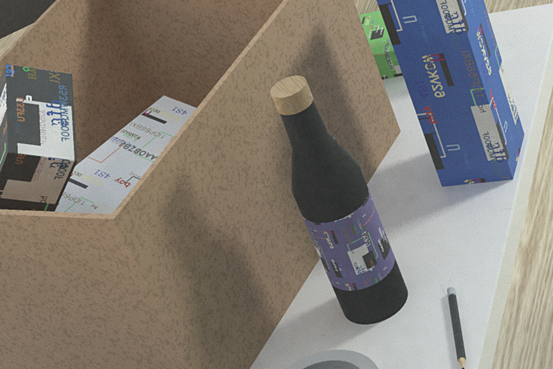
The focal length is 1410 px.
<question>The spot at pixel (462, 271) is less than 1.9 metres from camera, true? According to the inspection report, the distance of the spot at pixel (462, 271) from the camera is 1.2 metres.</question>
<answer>Yes.</answer>
